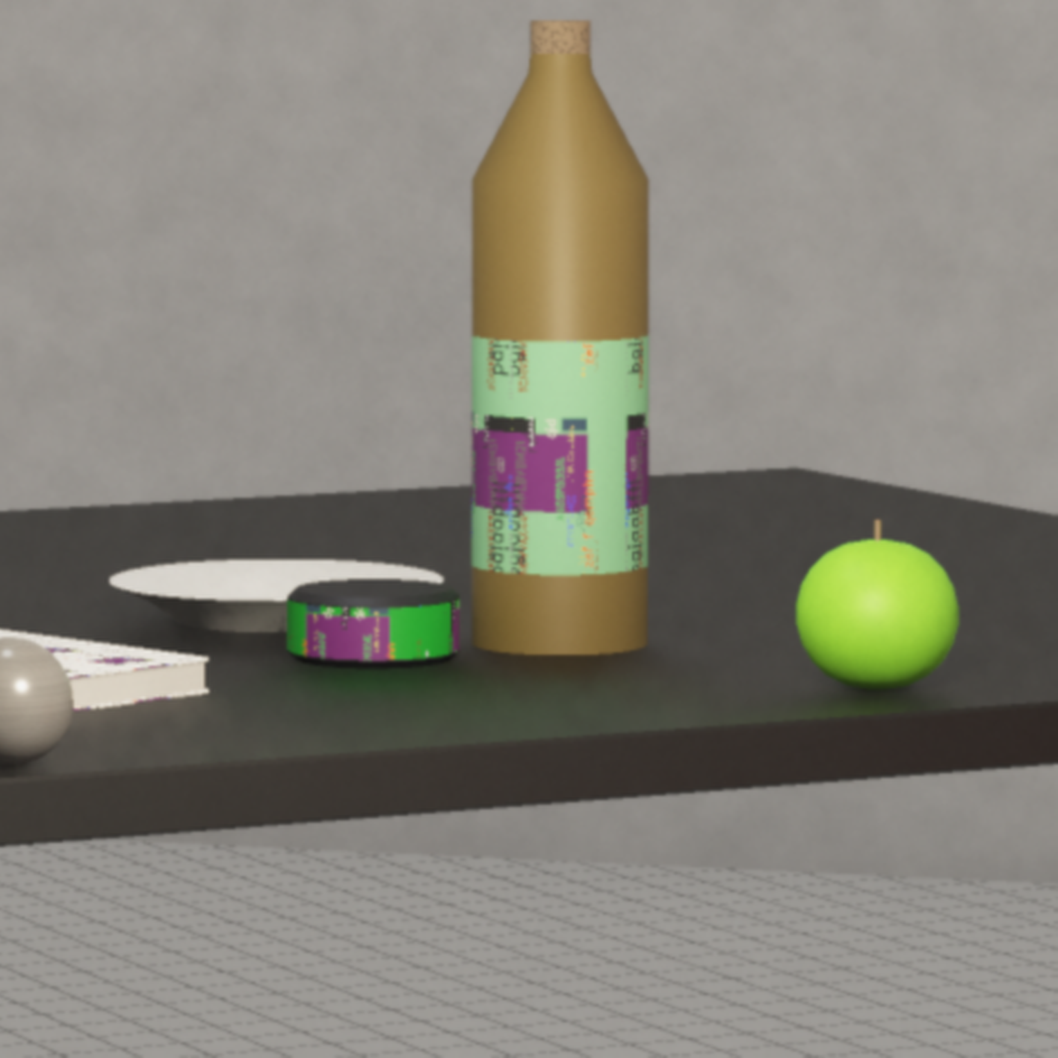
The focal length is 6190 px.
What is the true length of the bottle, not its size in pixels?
0.31 meters
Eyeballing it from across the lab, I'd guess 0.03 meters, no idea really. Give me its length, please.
0.31 meters
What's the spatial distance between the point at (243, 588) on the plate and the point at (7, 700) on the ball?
0.59 meters
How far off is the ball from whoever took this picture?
2.68 meters
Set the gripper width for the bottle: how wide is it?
0.09 meters
